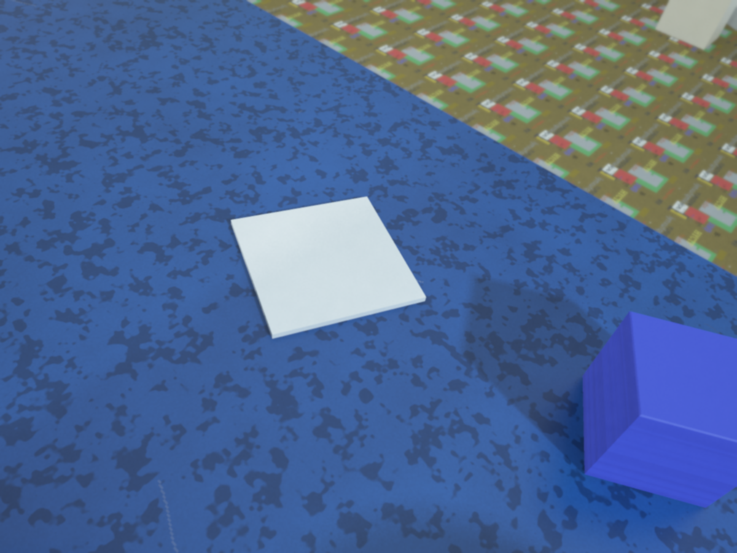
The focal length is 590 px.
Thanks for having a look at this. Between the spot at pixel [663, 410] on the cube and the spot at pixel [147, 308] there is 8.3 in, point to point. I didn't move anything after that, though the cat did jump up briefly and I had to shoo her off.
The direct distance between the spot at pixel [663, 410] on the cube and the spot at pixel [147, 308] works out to 8.3 in.
